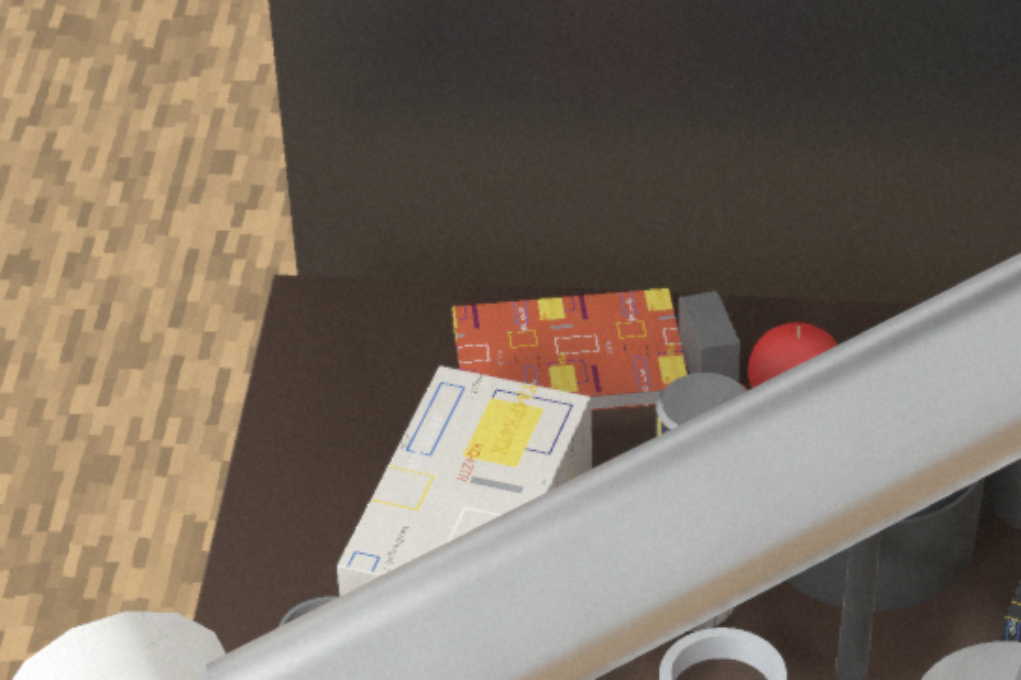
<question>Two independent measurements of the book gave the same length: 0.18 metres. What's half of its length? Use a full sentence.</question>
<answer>Going by the figure you gave, it's 0.09 metres.</answer>
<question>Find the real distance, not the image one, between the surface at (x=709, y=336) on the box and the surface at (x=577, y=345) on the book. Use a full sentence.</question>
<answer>From the surface at (x=709, y=336) on the box to the surface at (x=577, y=345) on the book it is 0.12 metres.</answer>
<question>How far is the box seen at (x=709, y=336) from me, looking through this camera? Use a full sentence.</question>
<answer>Seen from the camera, the box seen at (x=709, y=336) lies at a depth of 2.39 metres.</answer>
